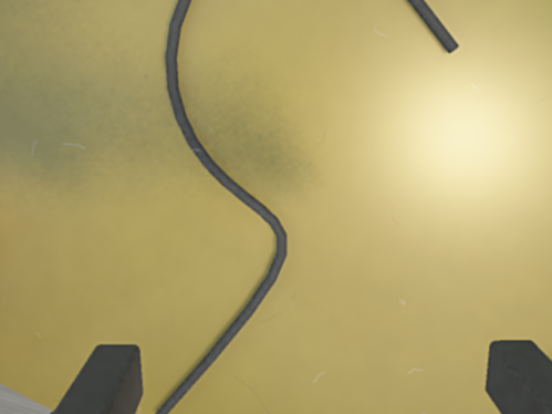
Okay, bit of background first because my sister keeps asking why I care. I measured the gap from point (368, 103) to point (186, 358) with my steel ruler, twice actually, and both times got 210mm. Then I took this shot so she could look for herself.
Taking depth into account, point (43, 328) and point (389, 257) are 239mm apart.
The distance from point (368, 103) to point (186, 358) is 210mm.
